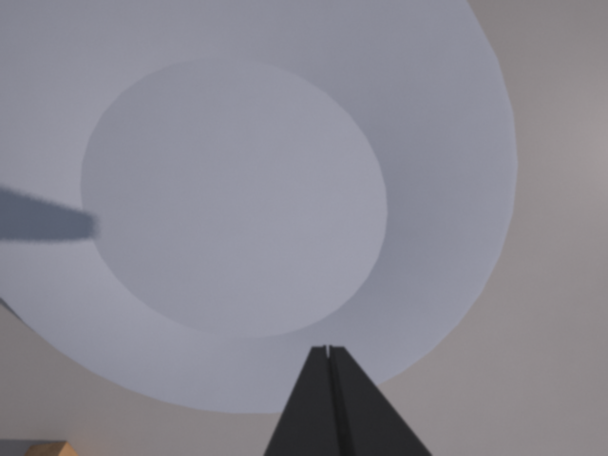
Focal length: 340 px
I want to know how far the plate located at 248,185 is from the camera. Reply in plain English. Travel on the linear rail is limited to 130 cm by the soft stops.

The z-distance from the camera to the plate located at 248,185 is 16.6 cm.

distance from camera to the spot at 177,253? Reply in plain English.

Relative to the camera, the spot at 177,253 sits at a depth of 18.3 cm.

